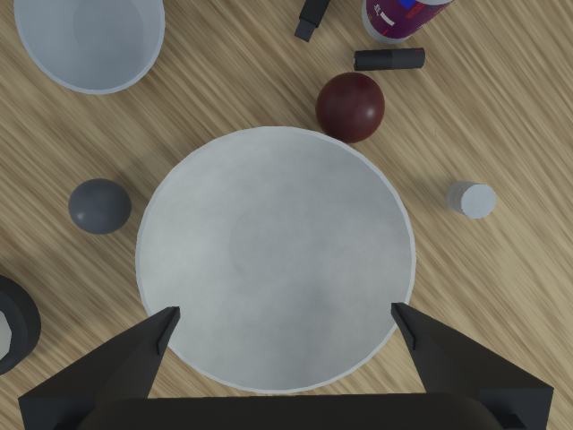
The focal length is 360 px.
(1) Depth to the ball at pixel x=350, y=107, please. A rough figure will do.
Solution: 24 cm.
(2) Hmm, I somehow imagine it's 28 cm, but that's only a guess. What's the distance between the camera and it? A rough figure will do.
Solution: 24 cm.
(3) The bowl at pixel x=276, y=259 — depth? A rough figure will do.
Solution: 30 cm.
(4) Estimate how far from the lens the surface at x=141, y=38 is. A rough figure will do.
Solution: 27 cm.
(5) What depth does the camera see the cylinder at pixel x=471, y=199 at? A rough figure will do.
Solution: 27 cm.
